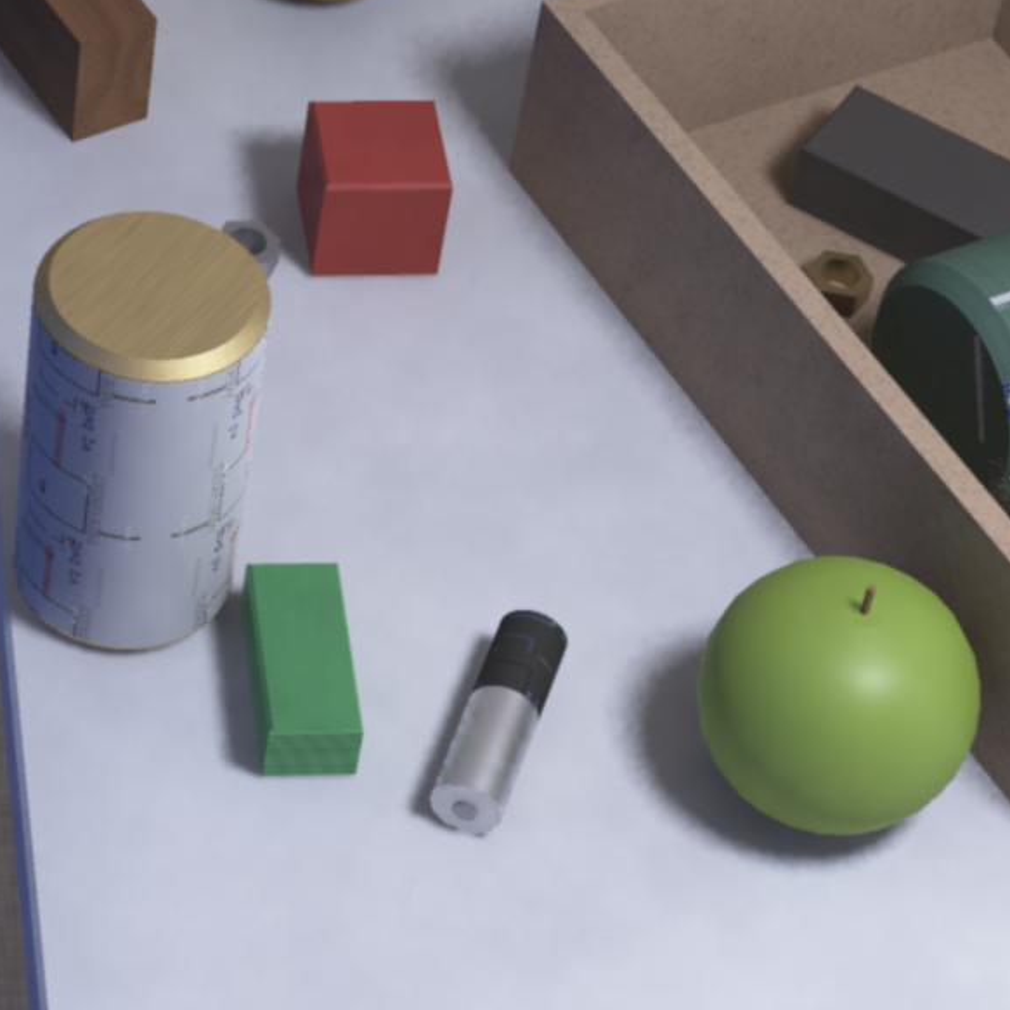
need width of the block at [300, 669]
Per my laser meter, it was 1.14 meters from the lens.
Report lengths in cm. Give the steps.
Depth = 114.0 cm (from the question)
Opposite edges: (250, 675), (352, 662)
Size in pixels = sqrt((352 - 250)^2 + (675 - 662)^2) = 103 px
Focal length ≈ 3980 px
Actual size = depth * size in pixels / focal length = 114.0 * 103 / 3980 = 3.0 cm
